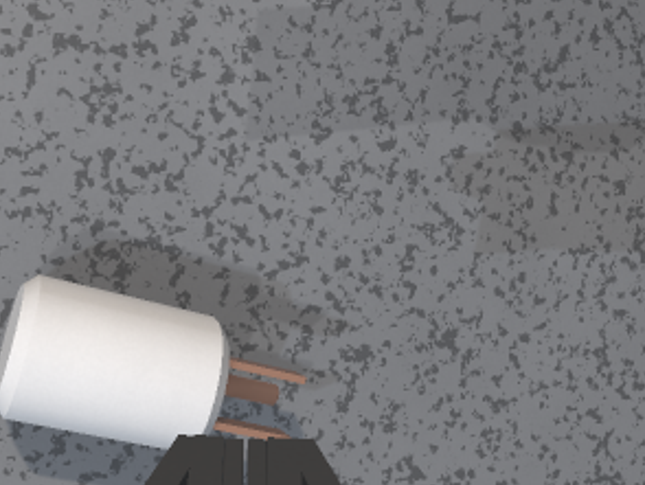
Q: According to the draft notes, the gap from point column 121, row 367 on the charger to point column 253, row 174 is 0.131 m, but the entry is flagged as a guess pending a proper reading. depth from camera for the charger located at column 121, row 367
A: The charger located at column 121, row 367 sits 0.155 m from the camera.
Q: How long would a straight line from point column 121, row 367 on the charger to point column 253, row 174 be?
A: The vector from point column 121, row 367 on the charger to point column 253, row 174 has a length of 0.059 m.
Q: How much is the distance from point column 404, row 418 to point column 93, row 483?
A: As the crow flies, point column 404, row 418 to point column 93, row 483 is 0.077 m.
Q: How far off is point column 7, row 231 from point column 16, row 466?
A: The Euclidean distance from point column 16, row 466 to point column 7, row 231 measures 0.05 m.
